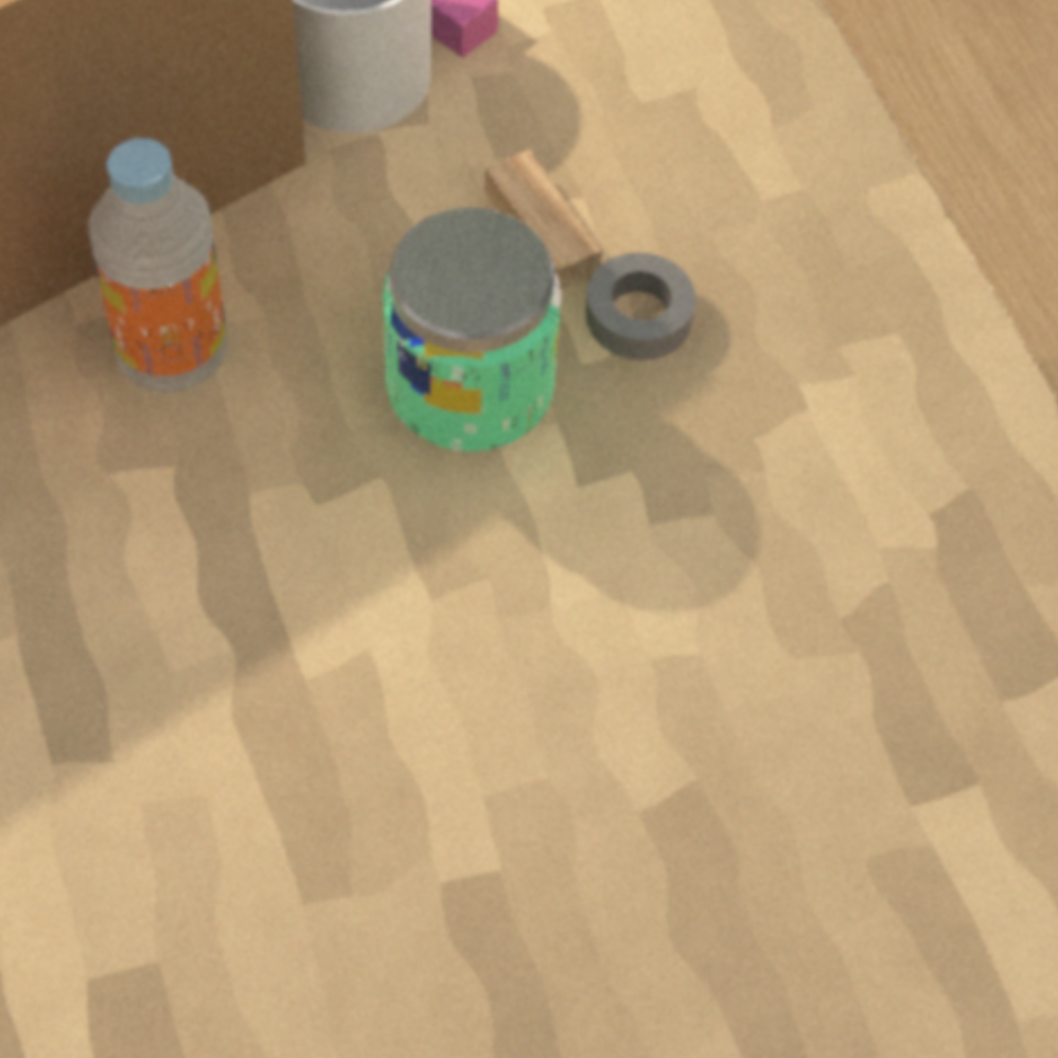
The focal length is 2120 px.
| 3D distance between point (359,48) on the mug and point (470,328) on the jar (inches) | 8.7 |
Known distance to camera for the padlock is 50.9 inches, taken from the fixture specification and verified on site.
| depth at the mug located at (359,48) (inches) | 45.8 |
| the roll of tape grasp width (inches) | 2.2 |
